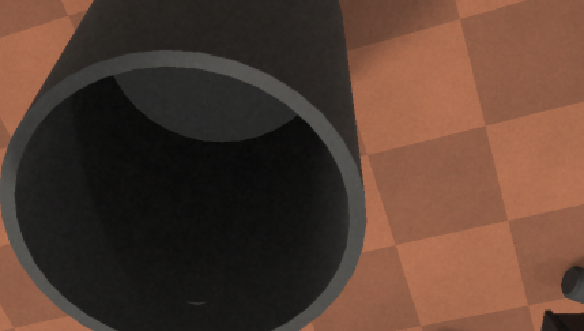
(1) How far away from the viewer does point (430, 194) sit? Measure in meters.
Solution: 0.26
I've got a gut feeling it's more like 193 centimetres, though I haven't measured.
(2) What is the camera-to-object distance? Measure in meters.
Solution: 0.26
